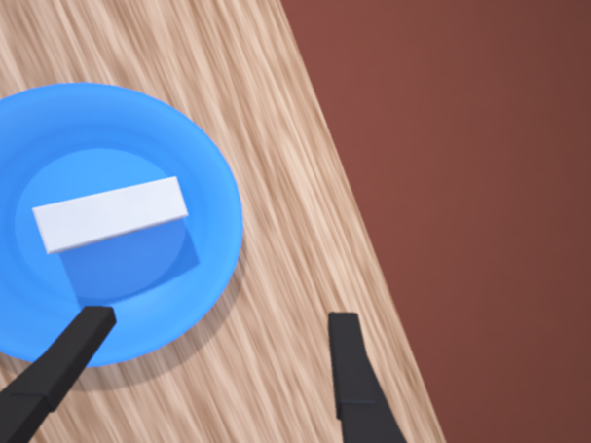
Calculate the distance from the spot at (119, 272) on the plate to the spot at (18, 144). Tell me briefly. Roughly 0.094 metres.
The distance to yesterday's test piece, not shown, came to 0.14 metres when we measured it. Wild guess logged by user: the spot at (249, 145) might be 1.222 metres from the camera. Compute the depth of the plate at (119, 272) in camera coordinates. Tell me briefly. Estimated at 0.226 metres.
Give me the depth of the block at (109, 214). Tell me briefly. Depth: 0.194 metres.
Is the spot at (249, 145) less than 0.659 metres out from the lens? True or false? True.
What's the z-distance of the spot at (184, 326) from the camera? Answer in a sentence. The camera is 0.228 metres from the spot at (184, 326).
